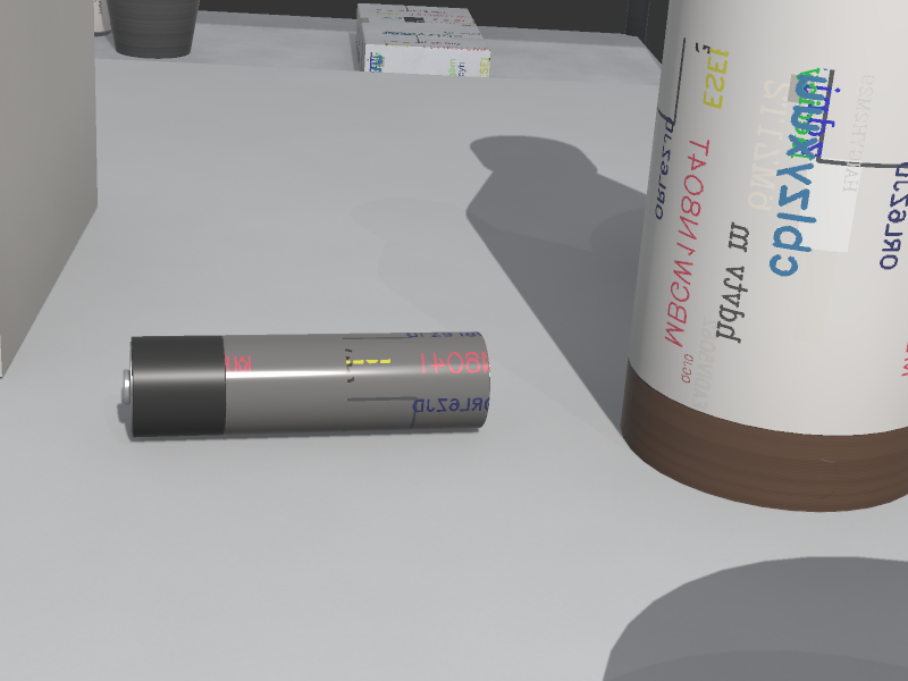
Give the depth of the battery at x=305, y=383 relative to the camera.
28.2 cm.
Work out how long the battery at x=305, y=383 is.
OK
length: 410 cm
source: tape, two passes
410 cm can't be right. It looks like about 6.6 cm.
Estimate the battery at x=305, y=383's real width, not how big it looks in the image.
1.8 cm.
